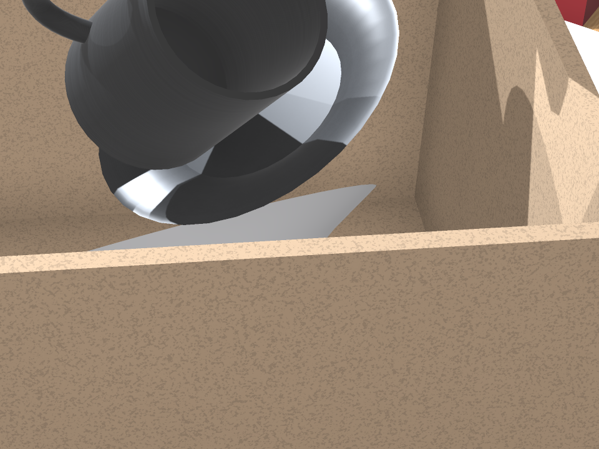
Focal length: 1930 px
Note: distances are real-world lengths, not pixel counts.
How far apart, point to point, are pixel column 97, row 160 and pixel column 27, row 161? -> Close to 36 millimetres.
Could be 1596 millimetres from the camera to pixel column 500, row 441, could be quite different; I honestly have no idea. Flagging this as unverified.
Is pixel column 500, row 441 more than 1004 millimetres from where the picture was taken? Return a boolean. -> False
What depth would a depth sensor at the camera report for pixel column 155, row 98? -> About 755 millimetres.
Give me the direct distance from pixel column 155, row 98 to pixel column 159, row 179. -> Estimated: 82 millimetres.
